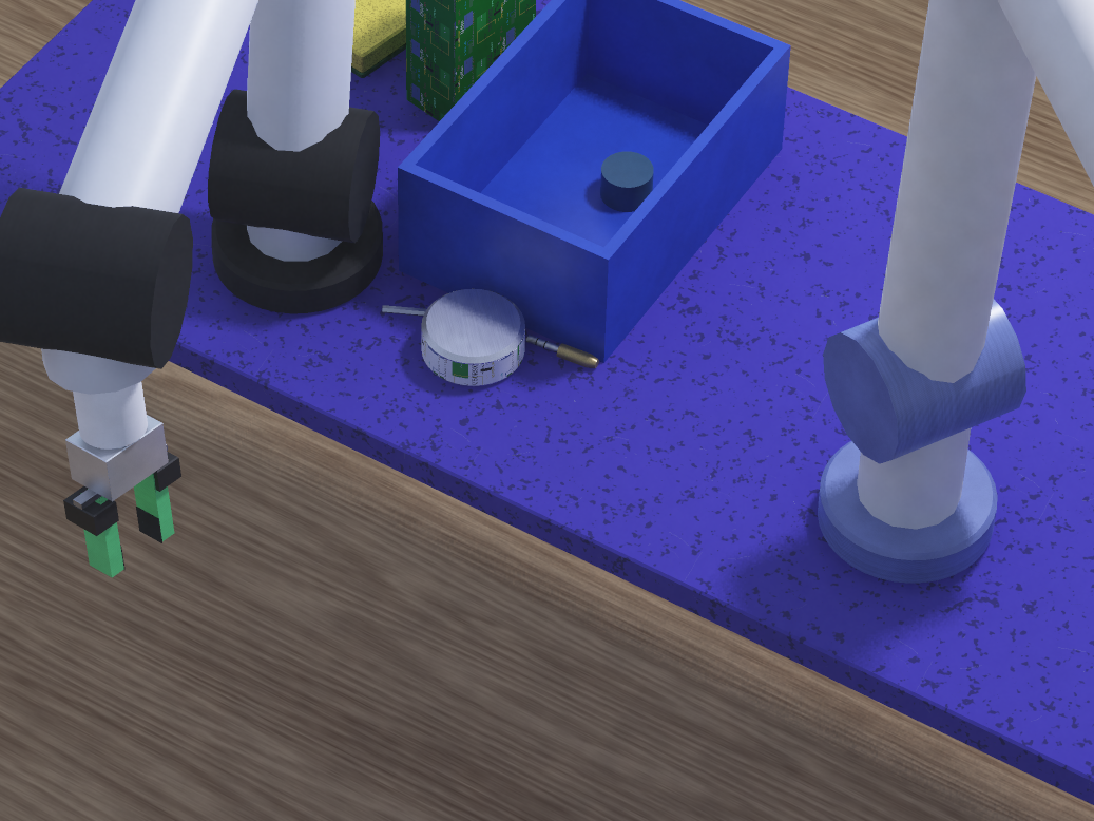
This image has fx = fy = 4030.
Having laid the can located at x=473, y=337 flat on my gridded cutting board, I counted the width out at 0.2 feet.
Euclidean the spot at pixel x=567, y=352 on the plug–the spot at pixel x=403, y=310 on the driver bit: 0.3 feet.
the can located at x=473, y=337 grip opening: 0.2 feet.
